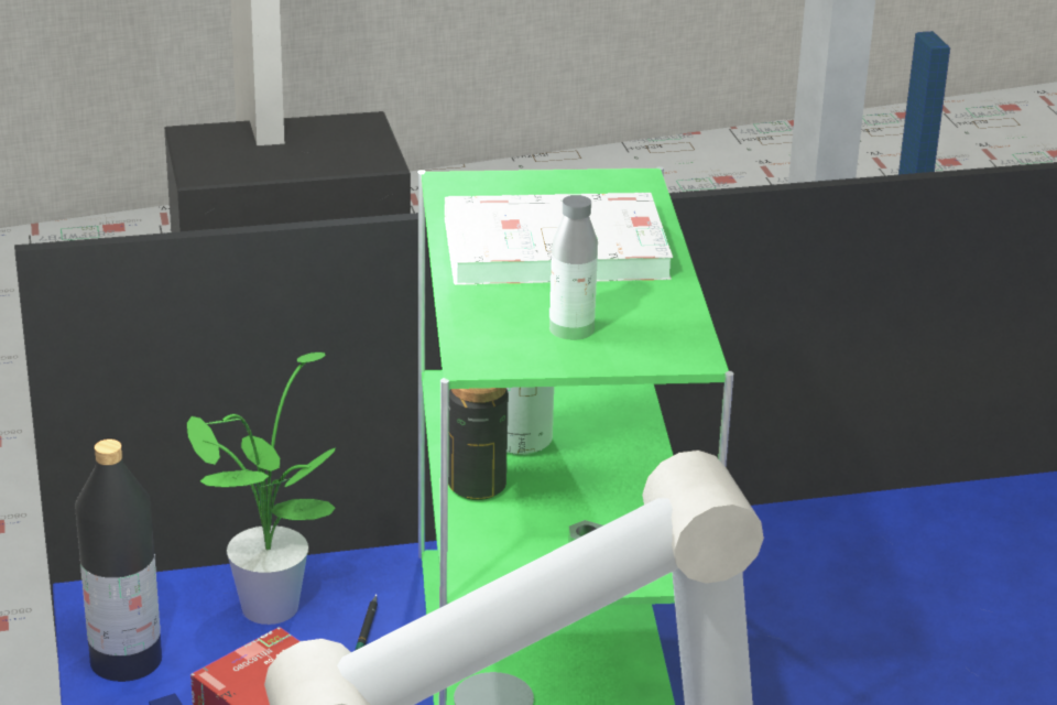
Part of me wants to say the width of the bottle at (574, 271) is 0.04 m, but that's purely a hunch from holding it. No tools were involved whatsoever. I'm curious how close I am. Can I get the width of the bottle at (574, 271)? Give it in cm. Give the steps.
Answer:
Depth ~ 220.7 cm
Edges: (551, 266), (595, 268)
Size in pixels = sqrt((595 - 551)**2 + (268 - 266)**2) = 44 px
Focal length ~ 2160 px
Actual size = depth * size in pixels / focal length = 220.7 * 44 / 2160 = 4.5 cm
